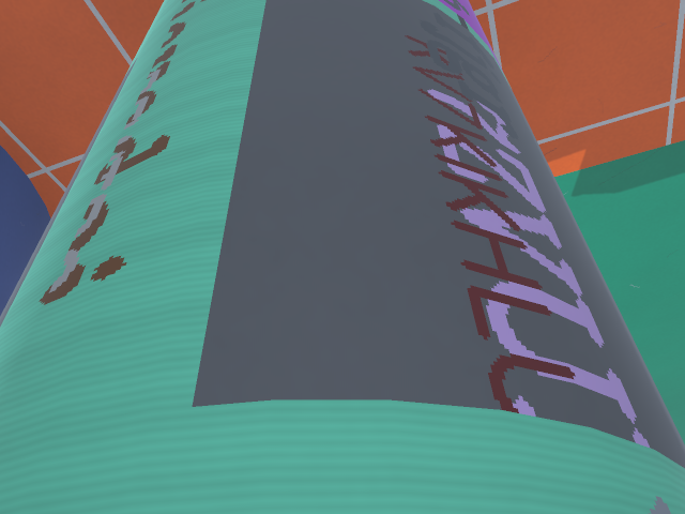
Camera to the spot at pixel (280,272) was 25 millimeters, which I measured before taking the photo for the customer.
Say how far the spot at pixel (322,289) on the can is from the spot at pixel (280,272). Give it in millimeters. 2
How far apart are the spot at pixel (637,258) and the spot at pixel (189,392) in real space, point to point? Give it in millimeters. 167
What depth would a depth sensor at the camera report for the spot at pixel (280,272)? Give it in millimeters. 25
